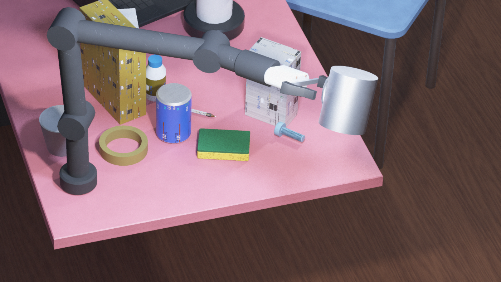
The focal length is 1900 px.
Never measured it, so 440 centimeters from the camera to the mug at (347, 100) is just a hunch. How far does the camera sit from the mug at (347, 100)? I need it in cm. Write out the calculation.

Actual size ≈ 9.5 cm
Endpoints: (322, 94), (371, 106)
Apparent size = √((371 − 322)² + (106 − 94)²) = 50 px
Distance from the camera = focal length × actual size / apparent size = 1900 × 9.5 / 50 = 361.0 cm
